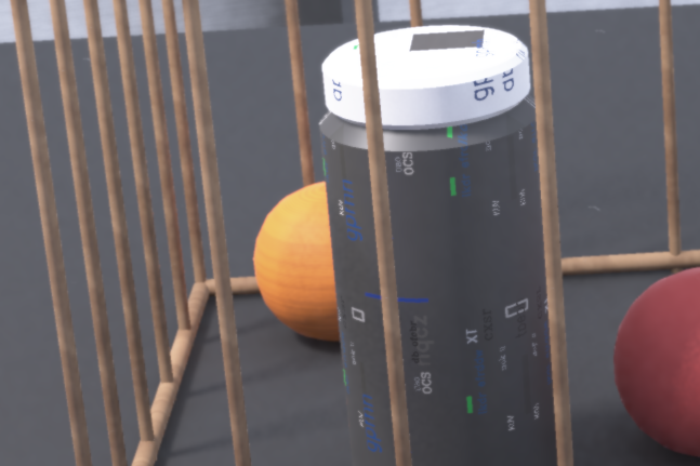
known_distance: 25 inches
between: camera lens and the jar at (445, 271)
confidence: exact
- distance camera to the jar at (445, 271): 25 inches
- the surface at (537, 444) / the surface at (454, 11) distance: 113 inches
